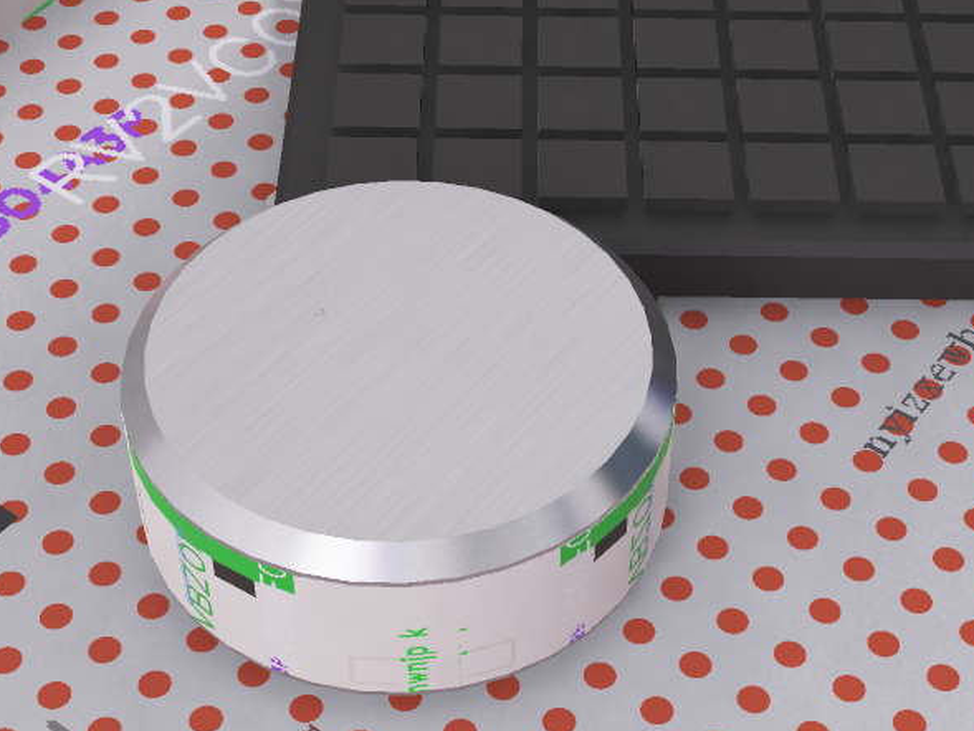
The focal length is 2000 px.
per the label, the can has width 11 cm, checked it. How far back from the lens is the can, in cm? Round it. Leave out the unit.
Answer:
40
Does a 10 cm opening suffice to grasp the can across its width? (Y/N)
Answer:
N
